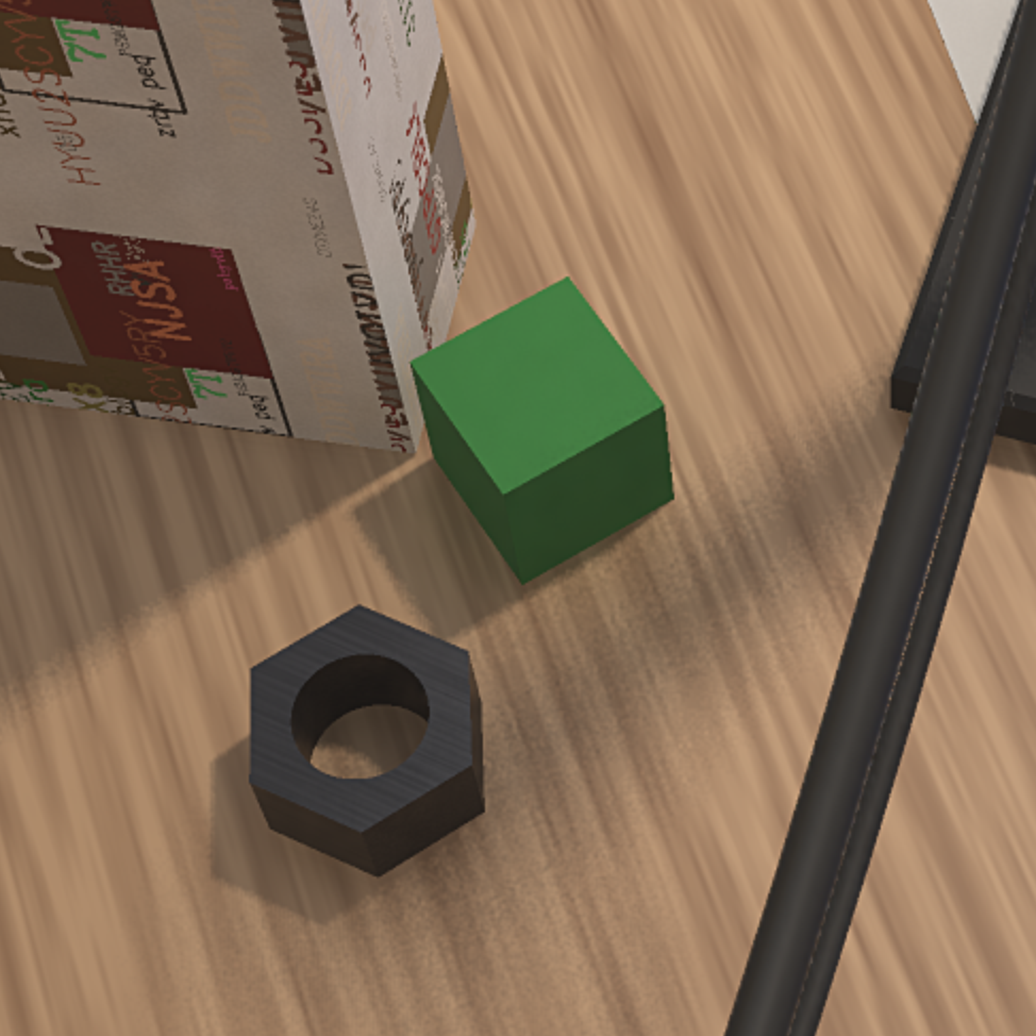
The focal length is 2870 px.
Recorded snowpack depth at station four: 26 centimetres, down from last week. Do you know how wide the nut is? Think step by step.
Distance ≈ 49.9 cm
Opposite edges: (260, 804), (473, 679)
Span in the image = √((473 − 260)² + (804 − 679)²) = 247 px
Real span = distance × span in the image ÷ focal length = 49.9 × 247 ÷ 2870 = 4.3 cm
